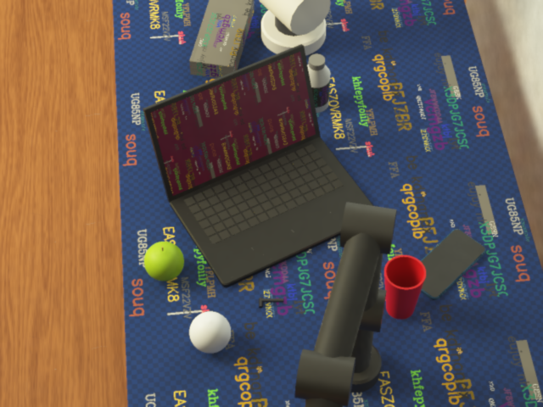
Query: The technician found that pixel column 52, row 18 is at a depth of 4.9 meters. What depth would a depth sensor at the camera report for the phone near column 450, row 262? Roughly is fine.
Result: 2.9 meters
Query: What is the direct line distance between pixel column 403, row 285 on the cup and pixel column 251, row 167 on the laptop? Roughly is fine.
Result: 0.5 meters
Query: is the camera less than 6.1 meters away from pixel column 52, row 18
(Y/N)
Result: Y
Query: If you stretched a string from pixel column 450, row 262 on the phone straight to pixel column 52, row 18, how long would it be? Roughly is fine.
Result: 2.5 meters
